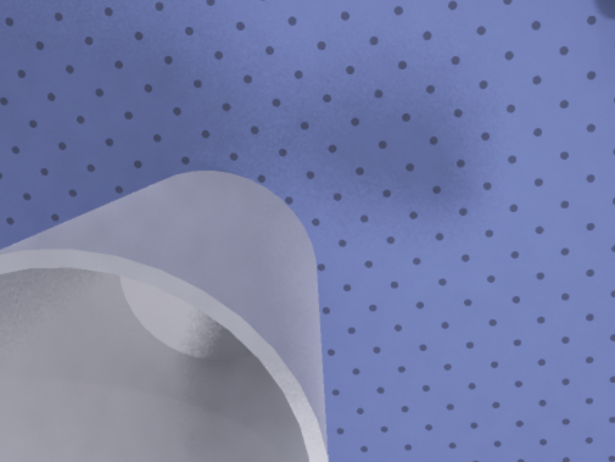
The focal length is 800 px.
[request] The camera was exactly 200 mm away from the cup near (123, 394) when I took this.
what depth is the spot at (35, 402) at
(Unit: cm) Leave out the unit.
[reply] 17.8
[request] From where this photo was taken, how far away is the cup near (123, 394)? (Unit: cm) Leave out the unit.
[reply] 20
